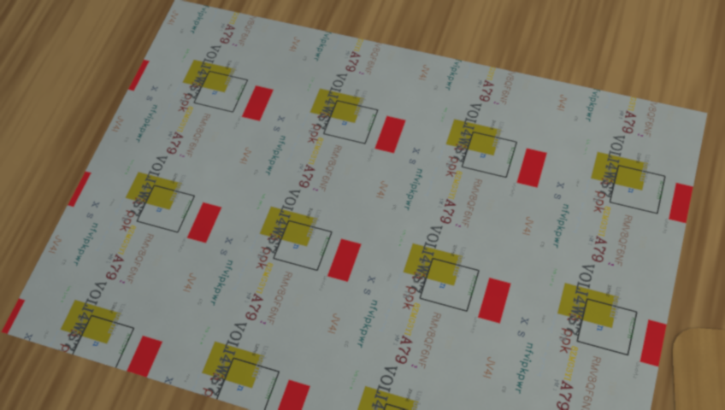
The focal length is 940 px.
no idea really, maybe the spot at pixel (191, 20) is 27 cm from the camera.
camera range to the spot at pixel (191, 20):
53 cm
